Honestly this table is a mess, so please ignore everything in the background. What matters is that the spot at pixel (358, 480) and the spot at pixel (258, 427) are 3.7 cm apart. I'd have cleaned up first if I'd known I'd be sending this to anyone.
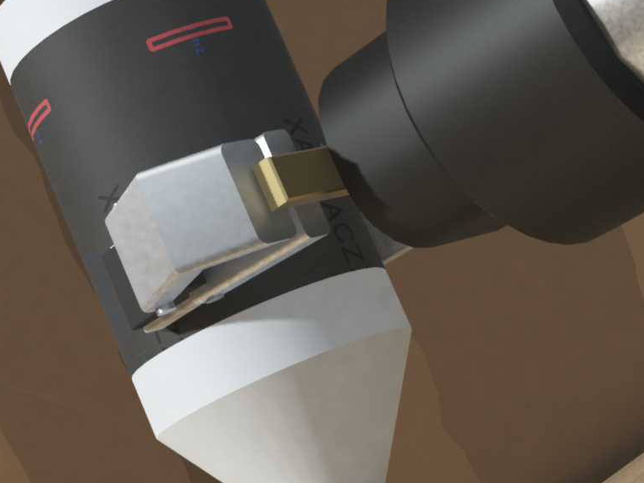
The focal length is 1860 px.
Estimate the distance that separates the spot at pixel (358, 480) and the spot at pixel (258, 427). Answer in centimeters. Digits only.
3.7
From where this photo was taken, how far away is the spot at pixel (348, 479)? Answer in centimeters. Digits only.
56.4
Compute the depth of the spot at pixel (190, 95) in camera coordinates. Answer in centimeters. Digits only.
56
